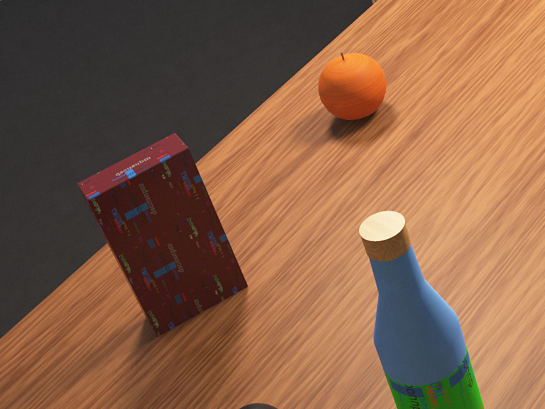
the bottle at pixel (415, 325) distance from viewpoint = 0.697 m
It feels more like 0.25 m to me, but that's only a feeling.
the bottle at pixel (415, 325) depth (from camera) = 0.697 m
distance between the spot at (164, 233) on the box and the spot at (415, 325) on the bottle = 0.355 m
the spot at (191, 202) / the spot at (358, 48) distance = 0.488 m
